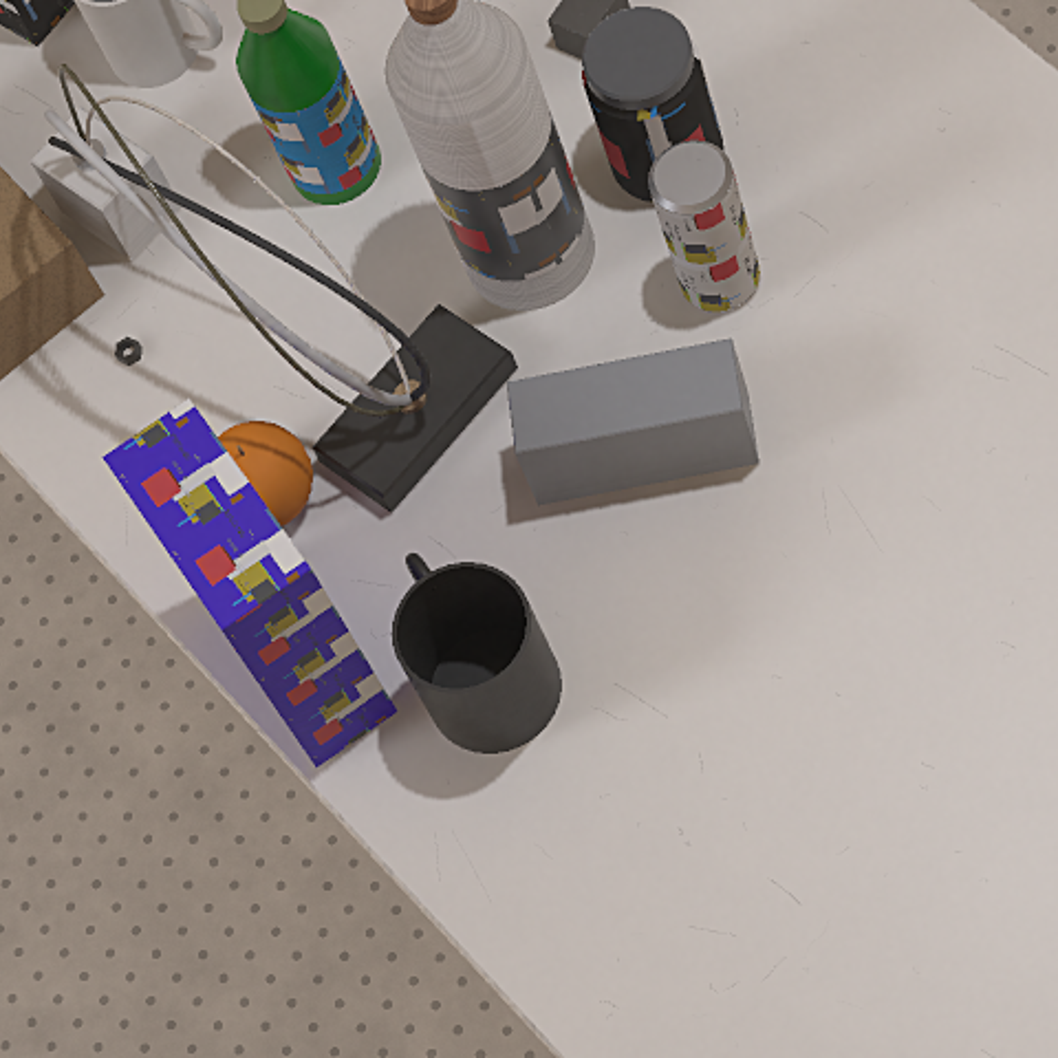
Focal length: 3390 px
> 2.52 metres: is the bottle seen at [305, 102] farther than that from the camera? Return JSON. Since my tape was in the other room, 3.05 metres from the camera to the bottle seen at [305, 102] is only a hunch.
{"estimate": false}
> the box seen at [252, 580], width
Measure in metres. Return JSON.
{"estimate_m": 0.06}
